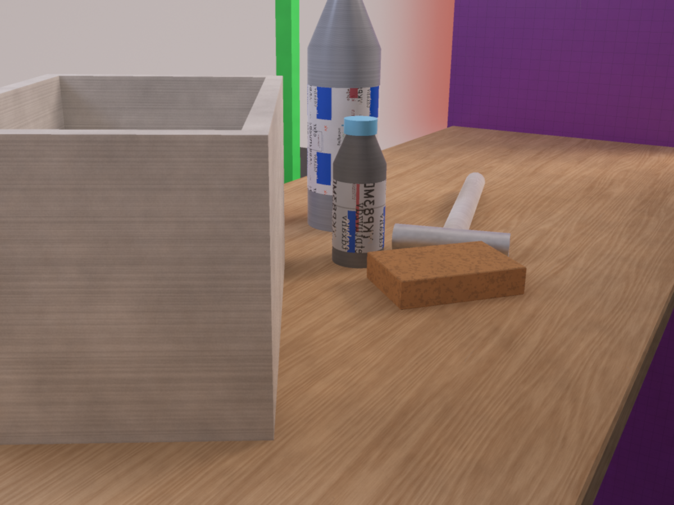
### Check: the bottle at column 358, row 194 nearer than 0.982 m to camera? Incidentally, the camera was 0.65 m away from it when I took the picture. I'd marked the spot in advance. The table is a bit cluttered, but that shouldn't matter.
yep

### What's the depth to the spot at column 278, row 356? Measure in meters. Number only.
0.489

